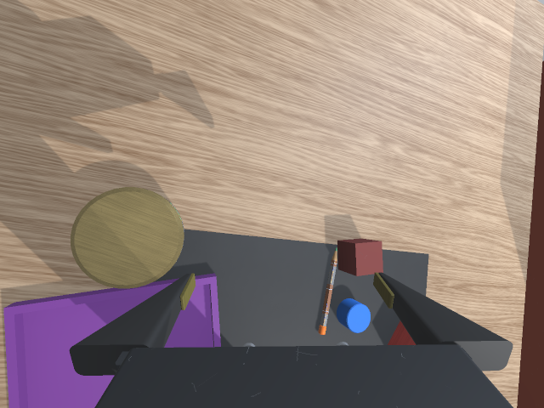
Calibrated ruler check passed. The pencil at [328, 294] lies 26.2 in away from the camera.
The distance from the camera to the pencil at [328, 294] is 26.2 in.
